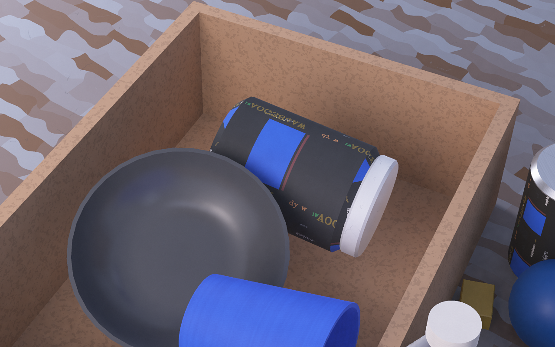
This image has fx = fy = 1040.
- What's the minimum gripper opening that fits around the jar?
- 7.4 cm.
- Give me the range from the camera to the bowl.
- 75.7 cm.
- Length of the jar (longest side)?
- 14.2 cm.
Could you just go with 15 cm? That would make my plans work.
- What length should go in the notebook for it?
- 14.2 cm.
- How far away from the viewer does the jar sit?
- 75.5 cm.
